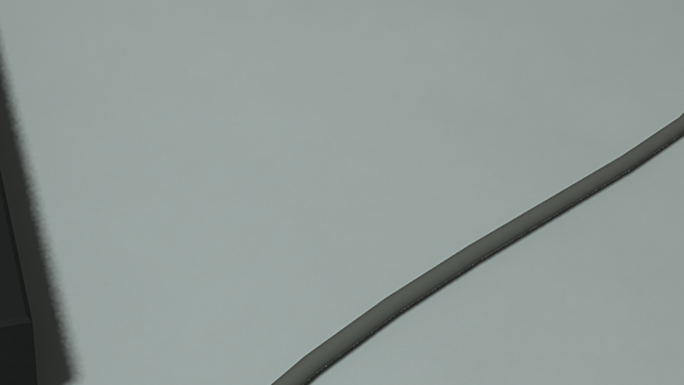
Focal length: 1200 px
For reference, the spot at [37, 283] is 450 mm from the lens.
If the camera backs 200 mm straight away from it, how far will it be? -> 650 mm
